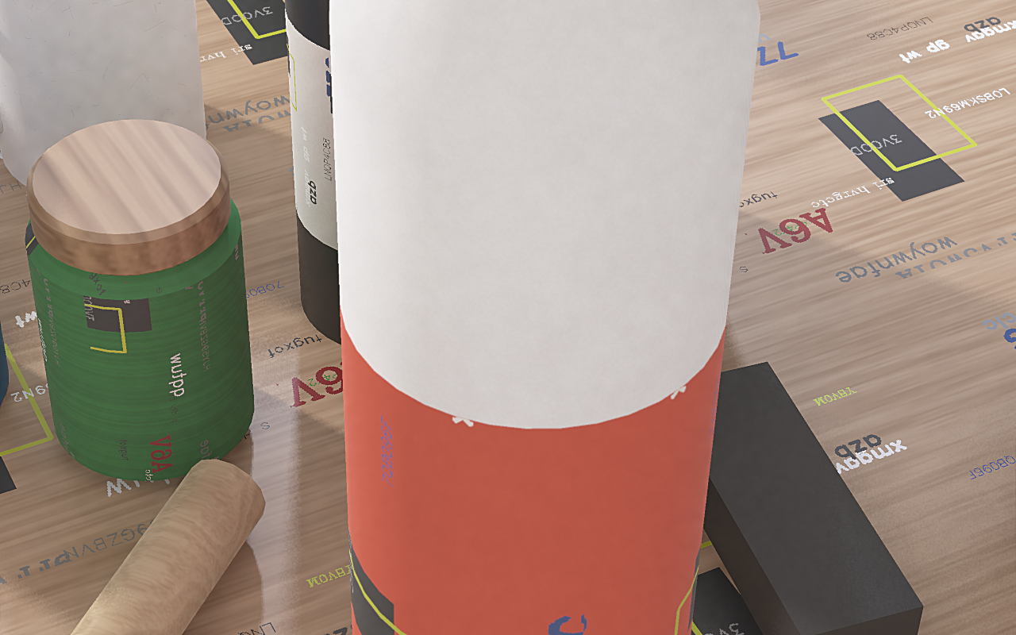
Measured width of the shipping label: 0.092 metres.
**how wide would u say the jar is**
0.06 metres

